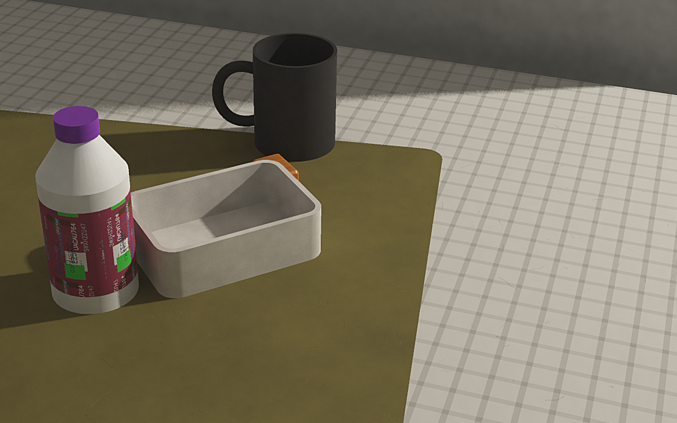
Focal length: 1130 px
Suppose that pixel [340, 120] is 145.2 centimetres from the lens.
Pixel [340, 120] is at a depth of 145.2 centimetres.
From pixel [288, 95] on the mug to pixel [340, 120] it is 15.7 centimetres.
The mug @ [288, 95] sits 130.9 centimetres from the camera.
